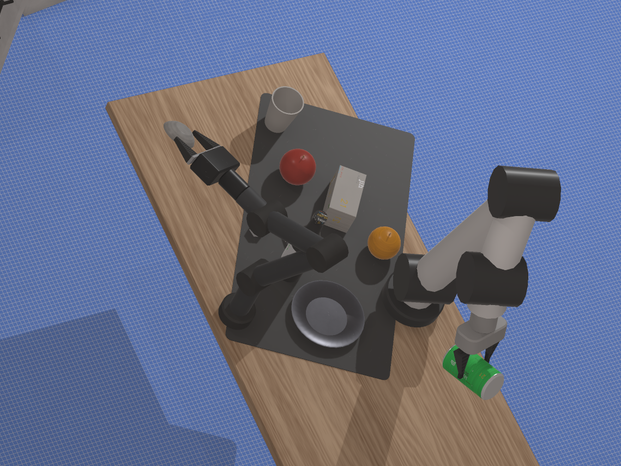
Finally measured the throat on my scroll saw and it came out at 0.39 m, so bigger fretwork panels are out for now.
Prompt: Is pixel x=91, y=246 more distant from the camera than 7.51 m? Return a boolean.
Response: false

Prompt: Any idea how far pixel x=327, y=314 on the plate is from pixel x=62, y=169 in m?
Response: 1.06 m

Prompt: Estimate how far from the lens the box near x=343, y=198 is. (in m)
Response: 5.75 m

